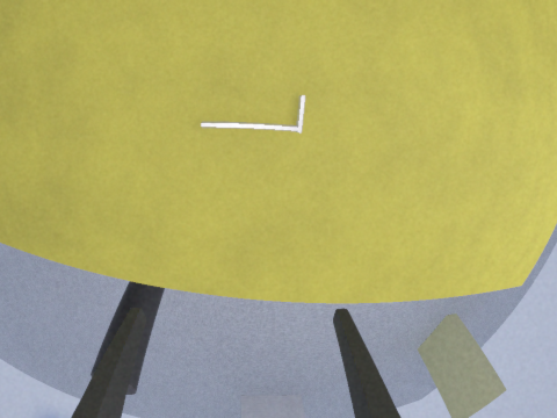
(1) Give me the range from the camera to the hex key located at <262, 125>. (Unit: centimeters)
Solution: around 16 cm
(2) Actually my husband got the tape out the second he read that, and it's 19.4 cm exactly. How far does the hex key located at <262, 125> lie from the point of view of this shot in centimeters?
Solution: 19.4 cm
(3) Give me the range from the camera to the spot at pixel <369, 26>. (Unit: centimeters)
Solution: around 16.7 cm
